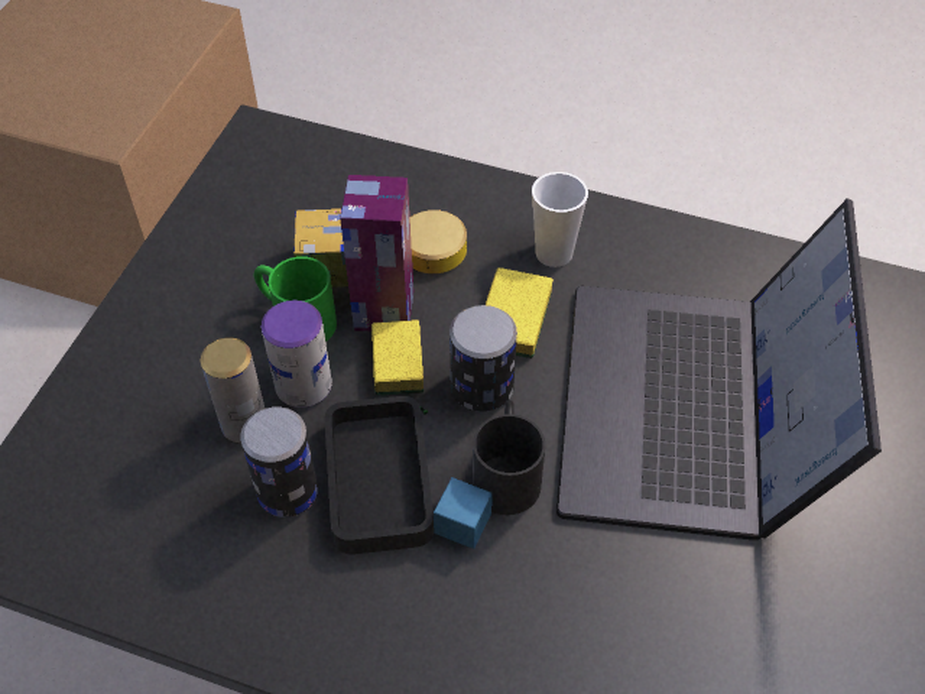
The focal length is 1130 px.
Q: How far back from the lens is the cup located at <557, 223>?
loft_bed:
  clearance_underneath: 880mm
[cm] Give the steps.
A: Real span ≈ 11.7 cm
Edge pixels: (560, 172), (560, 265)
Span in pixels = 265 − 172 = 93 px
Depth = focal length × real span ÷ span in pixels = 1130 × 11.7 ÷ 93 = 142.2 cm
